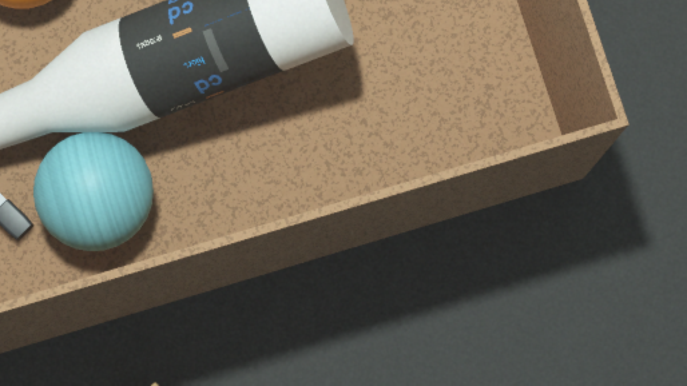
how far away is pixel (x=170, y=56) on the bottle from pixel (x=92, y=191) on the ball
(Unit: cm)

8.5

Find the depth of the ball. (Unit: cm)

107.9

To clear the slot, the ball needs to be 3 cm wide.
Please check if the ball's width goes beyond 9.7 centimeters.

no

